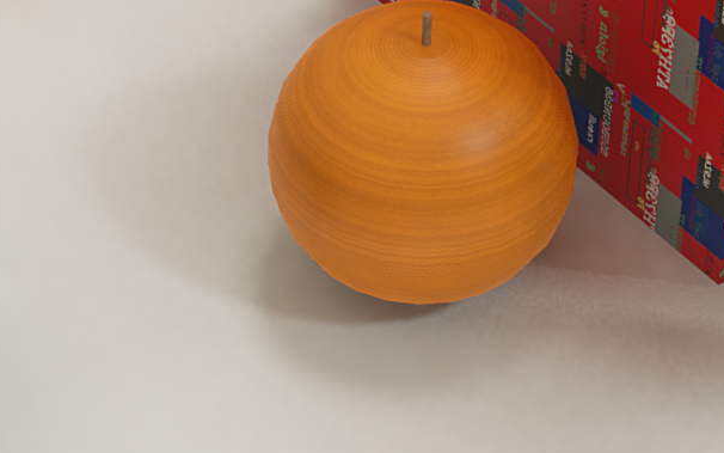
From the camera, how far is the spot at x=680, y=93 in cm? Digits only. 89
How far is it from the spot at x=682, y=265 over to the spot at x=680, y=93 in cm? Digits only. 5.7
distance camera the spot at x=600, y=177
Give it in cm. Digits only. 94.2
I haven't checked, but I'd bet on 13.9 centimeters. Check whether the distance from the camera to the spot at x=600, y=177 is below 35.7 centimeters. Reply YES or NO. NO
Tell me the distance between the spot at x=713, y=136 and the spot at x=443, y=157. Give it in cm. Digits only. 7.9
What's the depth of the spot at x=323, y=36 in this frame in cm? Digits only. 89.1
